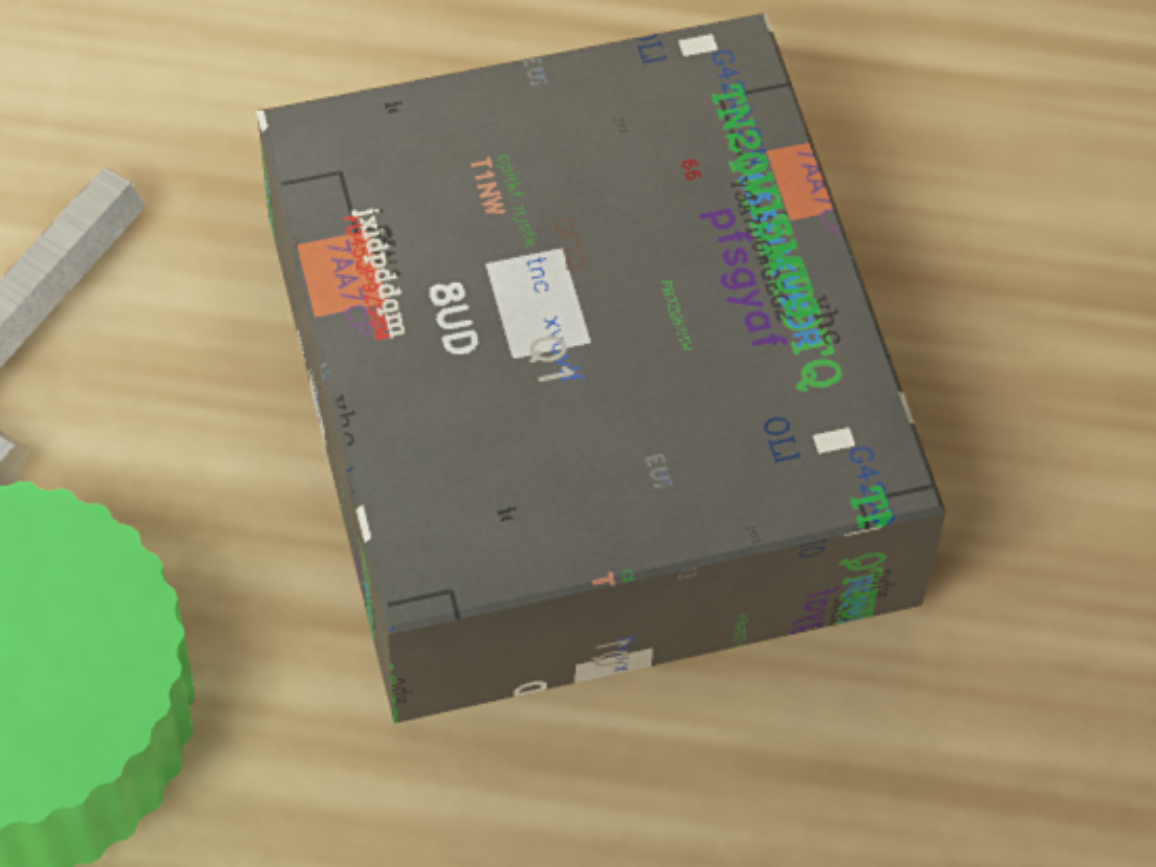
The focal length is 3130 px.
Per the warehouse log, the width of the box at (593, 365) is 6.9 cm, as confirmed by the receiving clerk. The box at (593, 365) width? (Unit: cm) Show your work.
Real size = 6.9 cm (from the question)
So the width is 6.9 cm.
